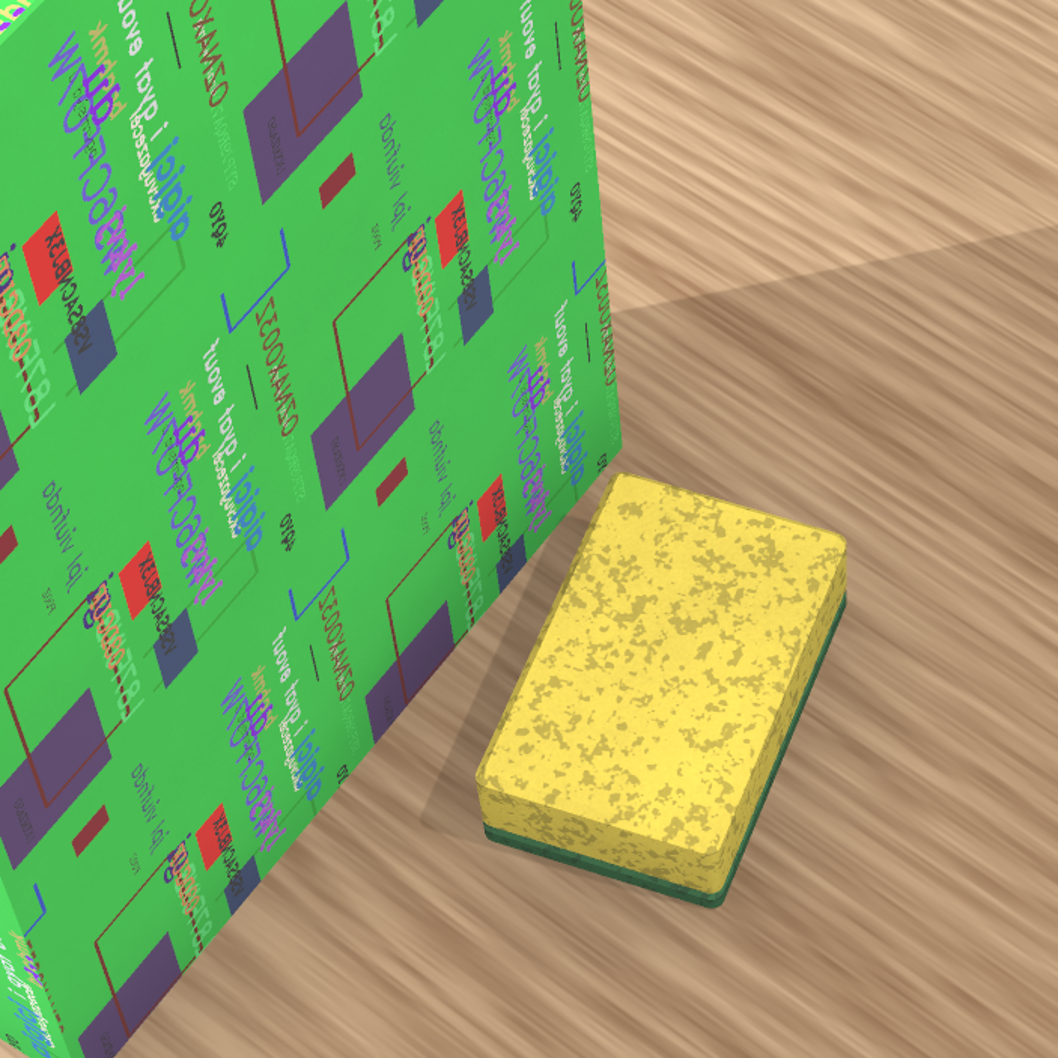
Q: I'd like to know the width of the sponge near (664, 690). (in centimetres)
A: 6
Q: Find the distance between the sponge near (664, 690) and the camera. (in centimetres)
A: 87
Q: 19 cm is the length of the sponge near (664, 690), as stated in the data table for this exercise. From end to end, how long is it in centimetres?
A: 19
